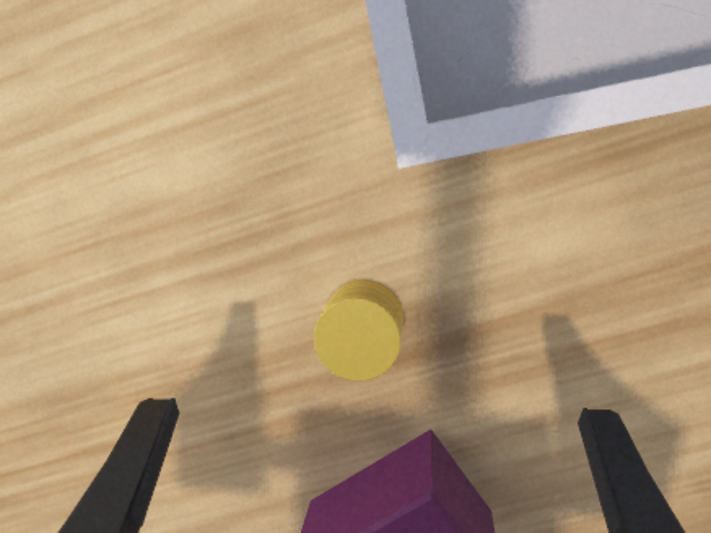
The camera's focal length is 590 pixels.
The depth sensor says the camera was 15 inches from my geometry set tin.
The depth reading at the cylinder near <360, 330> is 7.3 inches.
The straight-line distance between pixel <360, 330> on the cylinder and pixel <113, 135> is 4.2 inches.
